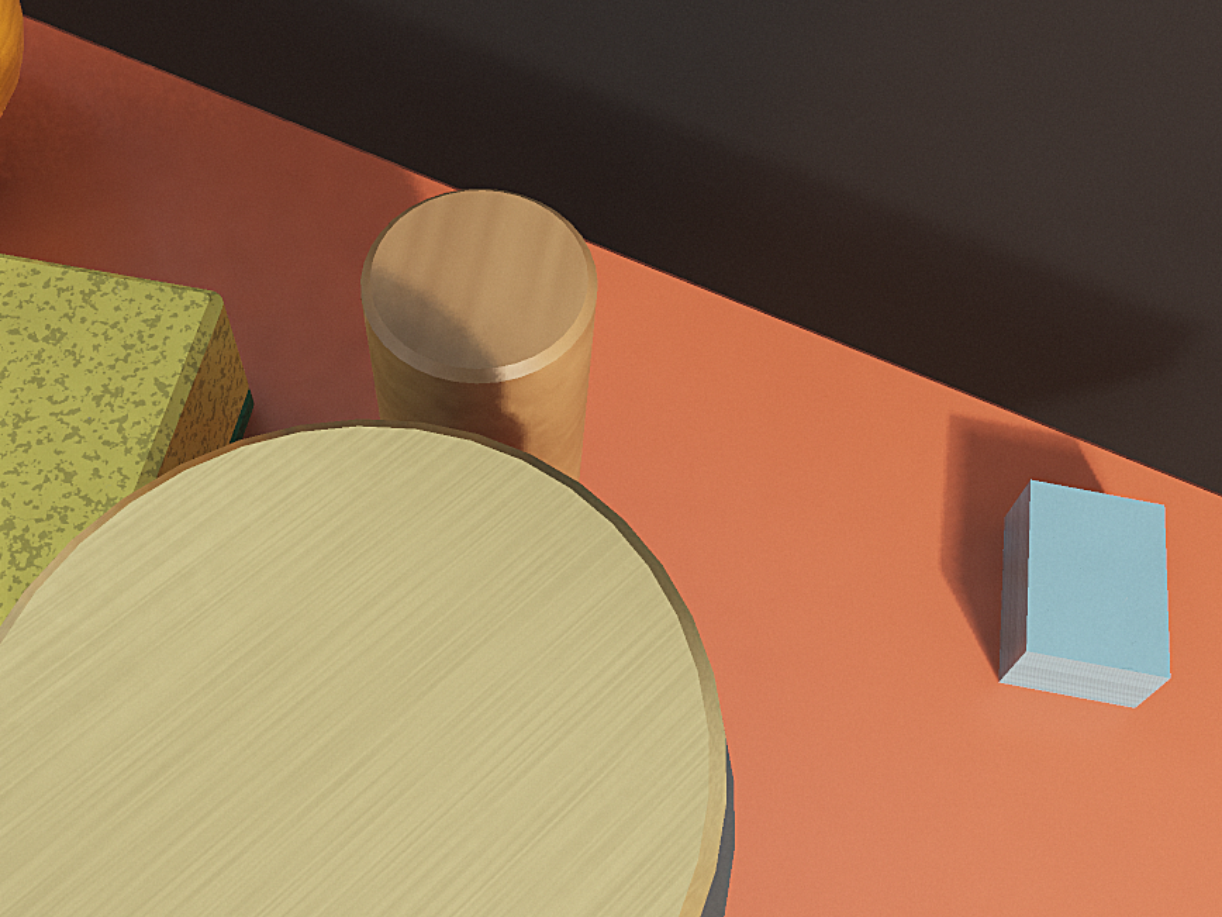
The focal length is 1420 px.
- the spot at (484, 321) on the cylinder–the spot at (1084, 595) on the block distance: 13.2 centimetres
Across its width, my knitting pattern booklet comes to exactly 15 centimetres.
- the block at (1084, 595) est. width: 3 centimetres
